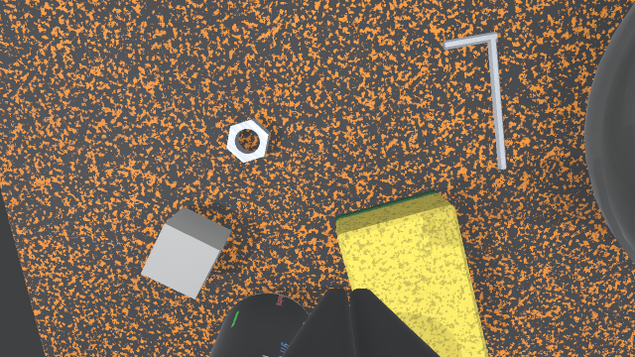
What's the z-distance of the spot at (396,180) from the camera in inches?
9.1 in
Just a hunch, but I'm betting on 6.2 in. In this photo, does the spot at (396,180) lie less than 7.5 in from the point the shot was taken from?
No
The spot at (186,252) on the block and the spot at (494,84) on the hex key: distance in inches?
6.8 in
